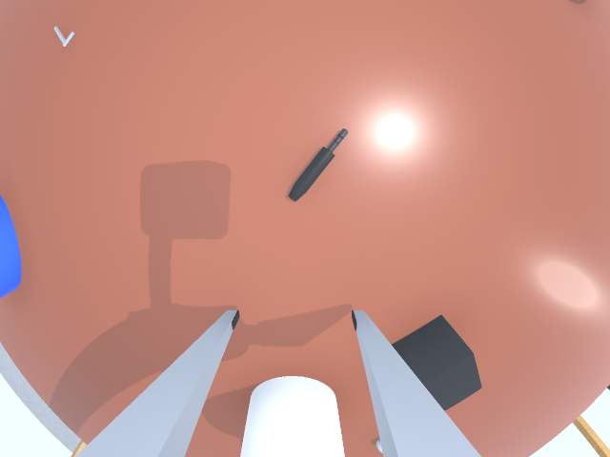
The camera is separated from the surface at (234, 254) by 146 millimetres.
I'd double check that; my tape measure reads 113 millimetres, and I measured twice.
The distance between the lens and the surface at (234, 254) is 113 millimetres.
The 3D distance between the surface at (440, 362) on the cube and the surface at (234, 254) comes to 104 millimetres.
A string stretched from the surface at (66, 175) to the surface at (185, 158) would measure 78 millimetres.
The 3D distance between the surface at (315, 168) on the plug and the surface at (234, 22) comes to 75 millimetres.
